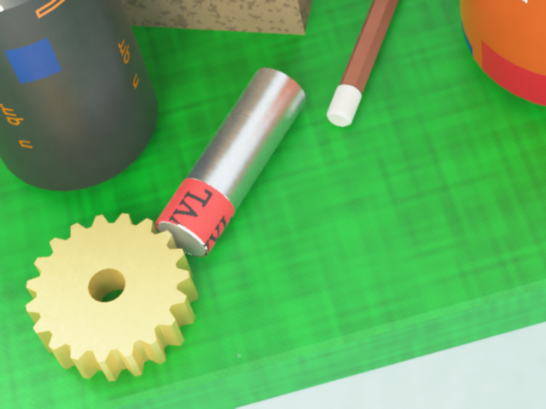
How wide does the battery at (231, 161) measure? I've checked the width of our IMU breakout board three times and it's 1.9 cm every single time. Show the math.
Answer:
Distance from the camera ≈ 50.5 cm
Edges: (207, 145), (256, 177)
Size in pixels = √((256 - 207)² + (177 - 145)²) = 59 px
Focal length ≈ 1450 px
Physical size = distance from the camera · size in pixels / focal length = 50.5 · 59 / 1450 = 2.1 cm
